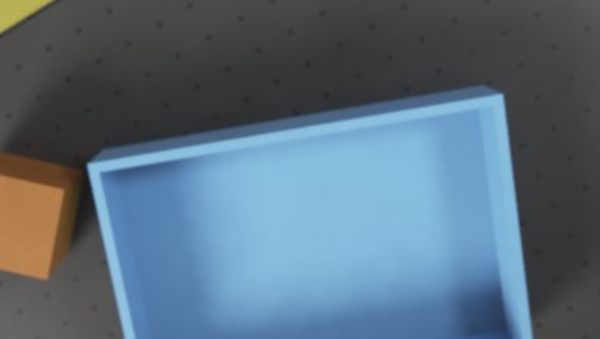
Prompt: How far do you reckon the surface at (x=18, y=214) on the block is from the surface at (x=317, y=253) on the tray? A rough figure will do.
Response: about 0.11 m

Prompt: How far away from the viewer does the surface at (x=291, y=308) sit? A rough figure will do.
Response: about 0.35 m

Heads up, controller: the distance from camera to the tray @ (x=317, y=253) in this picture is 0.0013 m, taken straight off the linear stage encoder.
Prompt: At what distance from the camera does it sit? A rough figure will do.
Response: About 0.35 m, going by the photo. Is 0.0013 m a typo?

